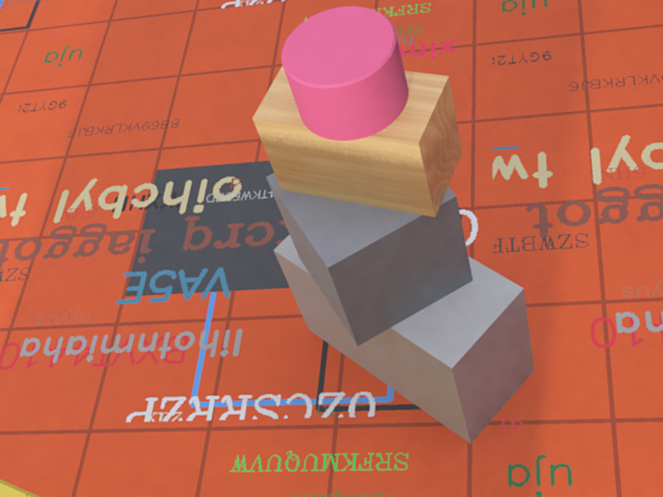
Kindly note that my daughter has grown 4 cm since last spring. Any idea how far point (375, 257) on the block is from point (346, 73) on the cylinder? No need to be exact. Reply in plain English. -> Close to 6 cm.
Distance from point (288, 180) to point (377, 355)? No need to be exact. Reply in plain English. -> Just about 8 cm.
